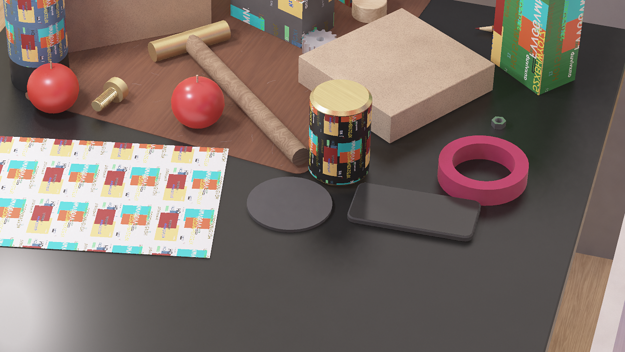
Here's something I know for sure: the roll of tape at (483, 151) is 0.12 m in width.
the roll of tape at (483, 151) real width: 0.12 m
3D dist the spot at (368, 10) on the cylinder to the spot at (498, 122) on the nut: 0.32 m
